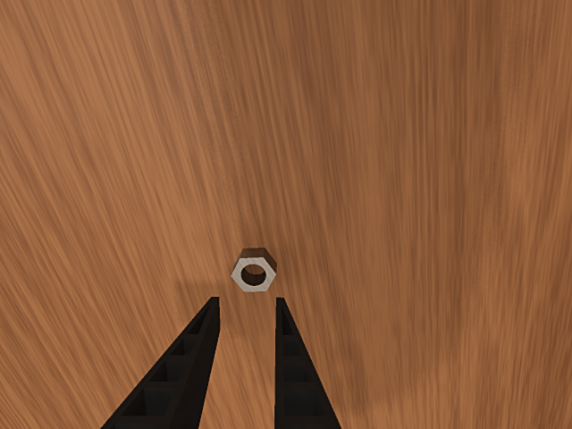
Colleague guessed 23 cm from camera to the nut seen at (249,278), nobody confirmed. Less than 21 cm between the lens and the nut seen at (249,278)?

yep

